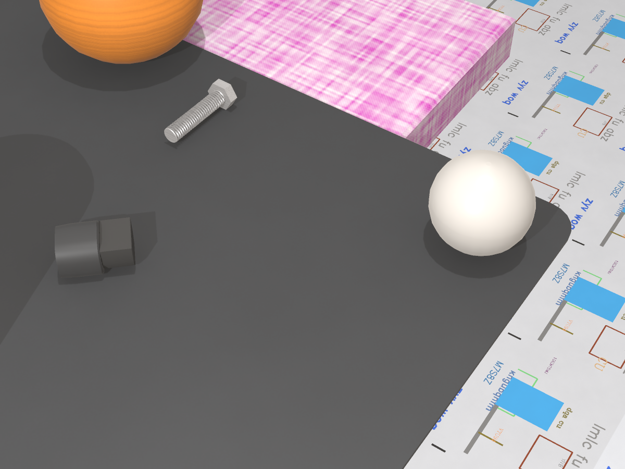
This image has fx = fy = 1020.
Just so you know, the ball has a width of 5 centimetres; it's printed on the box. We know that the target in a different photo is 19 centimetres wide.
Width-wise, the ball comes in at 5 centimetres.
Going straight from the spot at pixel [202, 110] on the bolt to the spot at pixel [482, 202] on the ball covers 17.9 centimetres.
